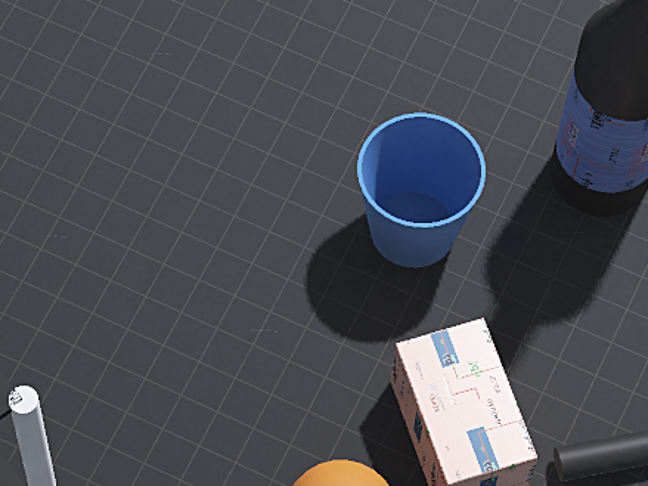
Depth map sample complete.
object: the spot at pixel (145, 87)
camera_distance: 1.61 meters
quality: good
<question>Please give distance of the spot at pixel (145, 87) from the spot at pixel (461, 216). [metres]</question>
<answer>0.25 meters</answer>
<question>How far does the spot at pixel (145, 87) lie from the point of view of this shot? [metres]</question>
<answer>1.61 meters</answer>
